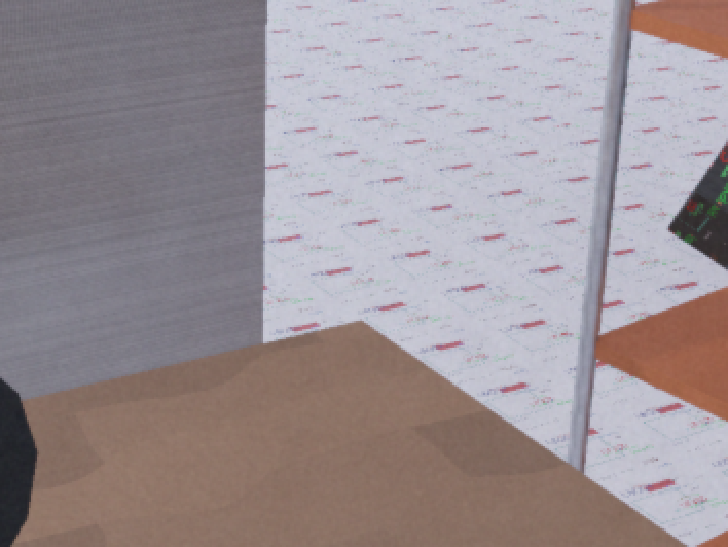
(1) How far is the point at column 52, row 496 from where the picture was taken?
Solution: 77.2 cm.
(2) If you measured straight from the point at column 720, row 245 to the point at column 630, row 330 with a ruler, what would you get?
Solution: 44.6 cm.
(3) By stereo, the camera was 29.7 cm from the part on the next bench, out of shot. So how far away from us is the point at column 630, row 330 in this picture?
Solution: 112.3 cm.
